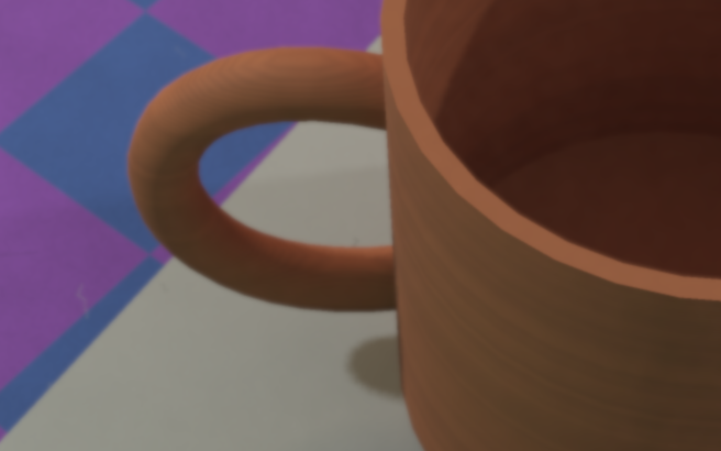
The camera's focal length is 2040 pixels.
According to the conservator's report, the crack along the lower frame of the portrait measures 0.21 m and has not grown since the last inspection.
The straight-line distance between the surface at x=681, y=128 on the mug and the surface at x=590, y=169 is 0.017 m.
